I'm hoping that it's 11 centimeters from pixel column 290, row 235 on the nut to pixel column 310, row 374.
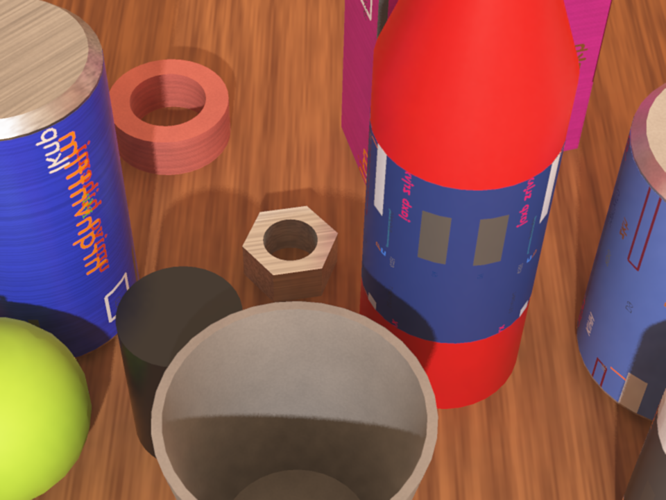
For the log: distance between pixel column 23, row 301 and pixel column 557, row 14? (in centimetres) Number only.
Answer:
20.4
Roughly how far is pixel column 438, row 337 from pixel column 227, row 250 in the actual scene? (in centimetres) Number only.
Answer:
11.4
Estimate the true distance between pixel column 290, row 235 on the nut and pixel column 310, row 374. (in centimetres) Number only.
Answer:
10.5
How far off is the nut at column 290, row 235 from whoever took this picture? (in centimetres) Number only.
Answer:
49.1
